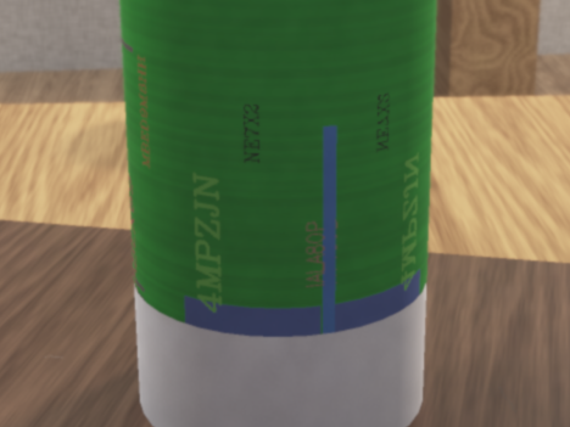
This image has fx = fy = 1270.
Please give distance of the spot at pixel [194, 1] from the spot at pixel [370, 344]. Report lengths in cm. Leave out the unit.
10.7
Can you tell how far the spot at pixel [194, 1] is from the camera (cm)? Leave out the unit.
31.4
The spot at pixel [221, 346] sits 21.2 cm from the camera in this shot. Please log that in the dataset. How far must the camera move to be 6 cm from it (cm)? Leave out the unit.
15.2
